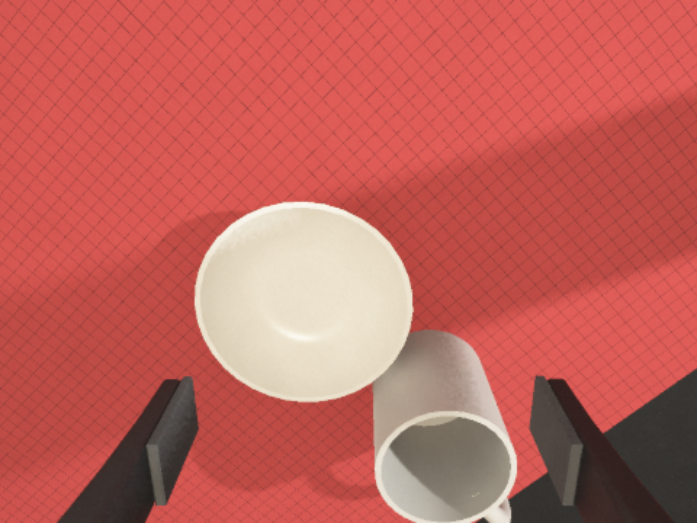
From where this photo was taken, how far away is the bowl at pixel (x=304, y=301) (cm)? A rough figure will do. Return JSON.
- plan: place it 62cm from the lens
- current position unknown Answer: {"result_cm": 34}
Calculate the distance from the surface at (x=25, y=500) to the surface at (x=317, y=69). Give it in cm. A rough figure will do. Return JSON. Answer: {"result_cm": 36}
